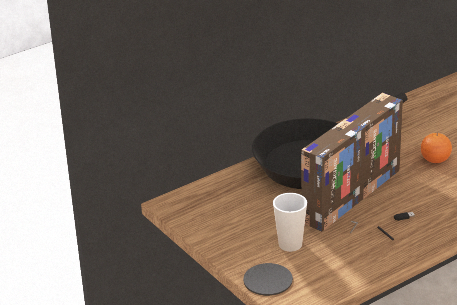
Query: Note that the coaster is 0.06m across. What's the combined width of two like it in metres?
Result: 0.12m
